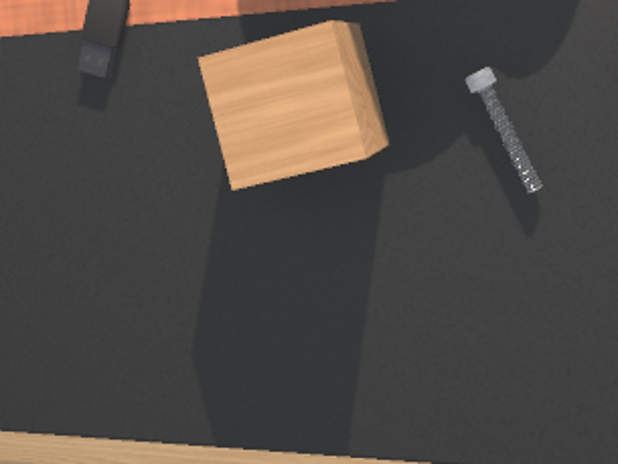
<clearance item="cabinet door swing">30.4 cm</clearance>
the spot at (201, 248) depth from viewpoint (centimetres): 37.9
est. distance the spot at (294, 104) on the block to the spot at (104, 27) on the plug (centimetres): 9.6
